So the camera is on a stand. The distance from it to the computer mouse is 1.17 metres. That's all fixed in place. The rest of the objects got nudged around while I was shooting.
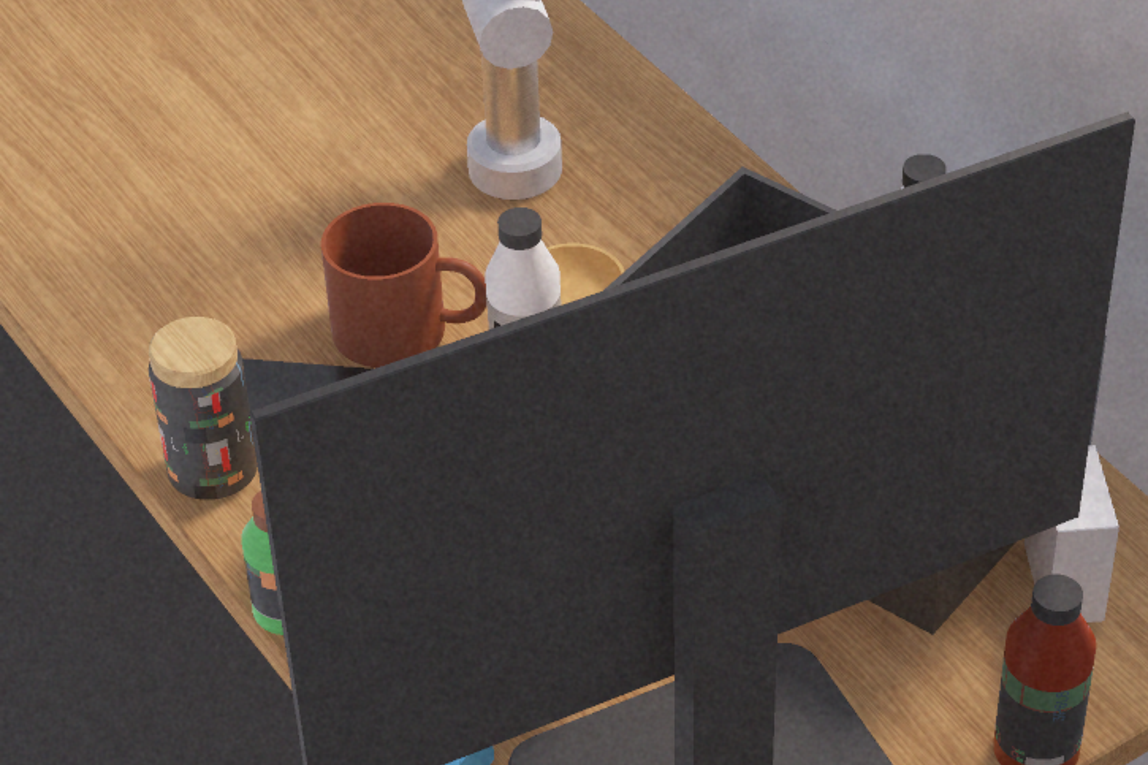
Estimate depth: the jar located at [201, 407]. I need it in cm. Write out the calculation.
Physical size: about 6.2 cm
Opposite edges: (158, 416), (248, 399)
Apparent size = sqrt((248 - 158)^2 + (416 - 399)^2) = 92 px
Focal length: about 2850 px
Depth = focal length * physical size / apparent size = 2850 * 6.2 / 92 = 192.1 cm
